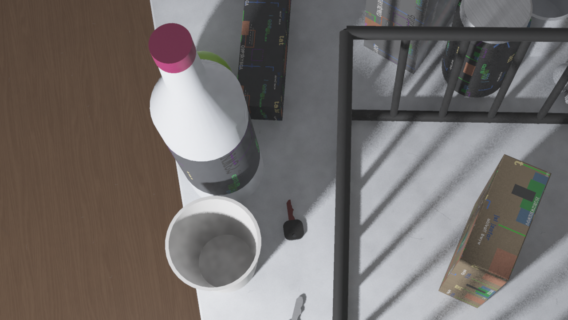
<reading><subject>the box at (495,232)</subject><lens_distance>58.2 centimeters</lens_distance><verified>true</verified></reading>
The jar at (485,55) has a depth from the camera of 66.9 centimeters.
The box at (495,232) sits 58.2 centimeters from the camera.
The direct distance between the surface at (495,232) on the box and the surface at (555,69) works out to 22.4 centimeters.
